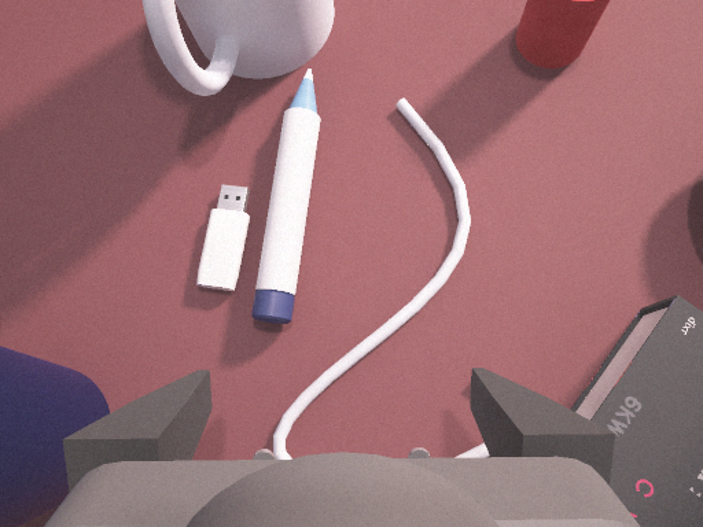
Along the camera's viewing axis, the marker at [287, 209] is 9.1 inches out.
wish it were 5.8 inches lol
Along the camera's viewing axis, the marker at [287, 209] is 9.1 inches out.
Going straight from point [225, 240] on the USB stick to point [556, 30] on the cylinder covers 6.5 inches.
